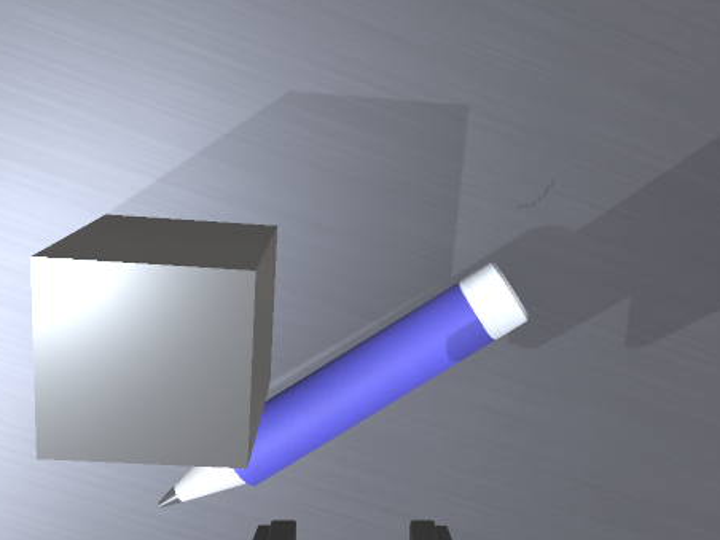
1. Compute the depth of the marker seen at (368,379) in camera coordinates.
179 millimeters.
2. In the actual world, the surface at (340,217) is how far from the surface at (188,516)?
97 millimeters.
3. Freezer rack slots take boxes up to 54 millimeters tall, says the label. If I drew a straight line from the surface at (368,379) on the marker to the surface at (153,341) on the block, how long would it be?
56 millimeters.
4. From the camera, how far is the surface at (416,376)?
179 millimeters.
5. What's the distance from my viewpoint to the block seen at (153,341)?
147 millimeters.
